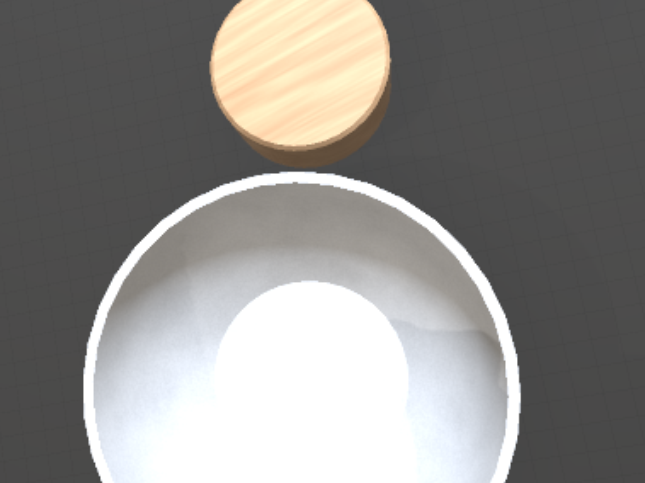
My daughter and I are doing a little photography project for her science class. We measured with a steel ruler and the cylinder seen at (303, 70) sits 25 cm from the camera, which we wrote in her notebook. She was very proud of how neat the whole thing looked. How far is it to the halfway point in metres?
That would be 0.125 m.
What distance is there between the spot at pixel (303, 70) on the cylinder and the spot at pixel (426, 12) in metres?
I get 0.059 m.
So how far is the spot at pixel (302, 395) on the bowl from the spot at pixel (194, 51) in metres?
0.136 m
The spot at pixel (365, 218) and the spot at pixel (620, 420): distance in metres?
It comes to 0.11 m.
